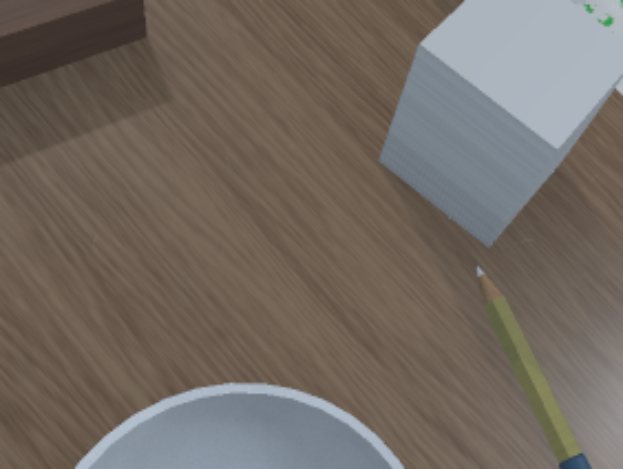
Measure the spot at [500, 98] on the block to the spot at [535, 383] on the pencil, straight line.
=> 0.1 m
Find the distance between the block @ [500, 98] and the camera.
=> 0.26 m
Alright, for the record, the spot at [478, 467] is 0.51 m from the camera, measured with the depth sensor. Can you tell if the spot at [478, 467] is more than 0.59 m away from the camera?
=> No
